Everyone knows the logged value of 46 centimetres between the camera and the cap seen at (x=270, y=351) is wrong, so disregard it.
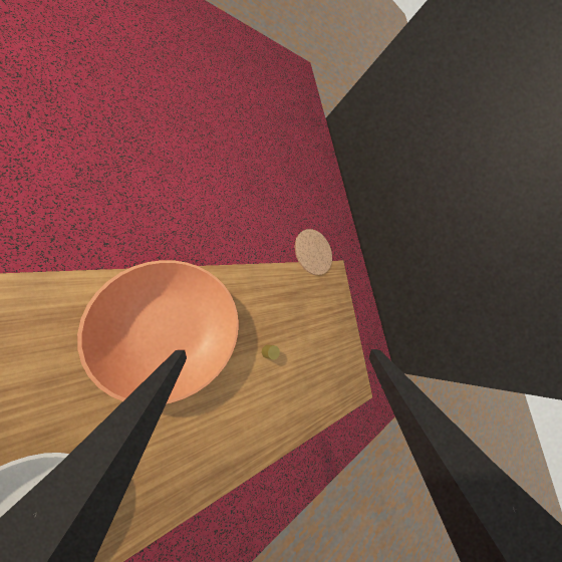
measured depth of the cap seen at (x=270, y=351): 31.6 centimetres
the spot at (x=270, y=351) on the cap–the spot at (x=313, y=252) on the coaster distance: 21.5 centimetres
